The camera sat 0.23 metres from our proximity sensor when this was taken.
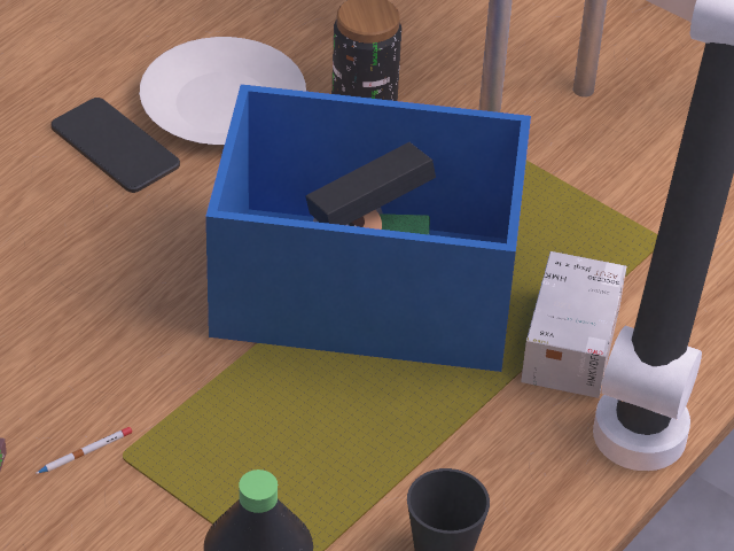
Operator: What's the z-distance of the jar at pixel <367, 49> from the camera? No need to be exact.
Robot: 2.4 metres
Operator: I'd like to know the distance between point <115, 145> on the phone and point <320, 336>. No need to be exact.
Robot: 0.4 metres
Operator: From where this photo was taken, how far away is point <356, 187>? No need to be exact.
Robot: 2.2 metres
